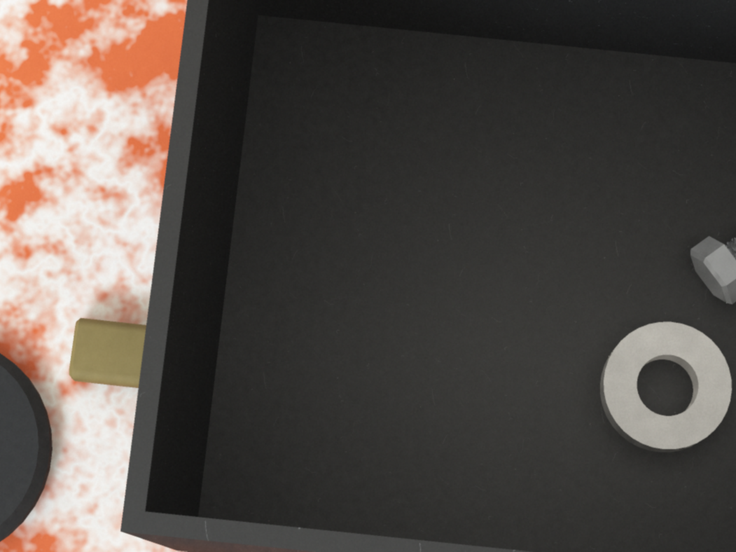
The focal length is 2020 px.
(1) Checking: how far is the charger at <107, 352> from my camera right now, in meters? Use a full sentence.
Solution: The distance from the camera to the charger at <107, 352> is 1.055 meters.
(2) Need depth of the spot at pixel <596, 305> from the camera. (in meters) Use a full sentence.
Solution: Seen from the camera, the spot at pixel <596, 305> lies at a depth of 1.072 meters.
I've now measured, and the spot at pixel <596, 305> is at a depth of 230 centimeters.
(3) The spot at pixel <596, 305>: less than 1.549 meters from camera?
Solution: no
